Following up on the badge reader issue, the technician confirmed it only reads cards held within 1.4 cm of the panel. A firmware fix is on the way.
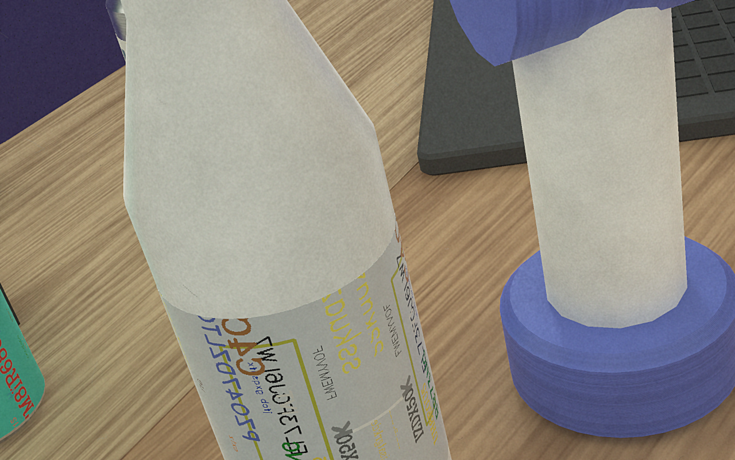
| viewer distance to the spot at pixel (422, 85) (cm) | 58.3 |
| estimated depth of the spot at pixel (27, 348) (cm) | 40 |
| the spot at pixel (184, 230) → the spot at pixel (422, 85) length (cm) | 38.2 |
